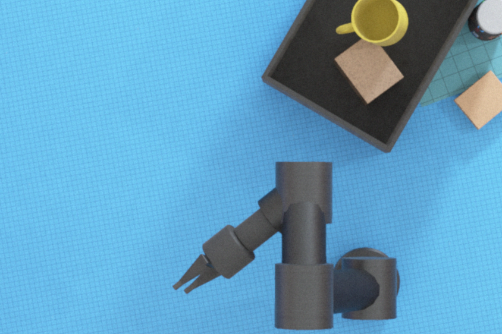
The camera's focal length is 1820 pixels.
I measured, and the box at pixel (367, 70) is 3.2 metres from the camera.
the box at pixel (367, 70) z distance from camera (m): 3.2
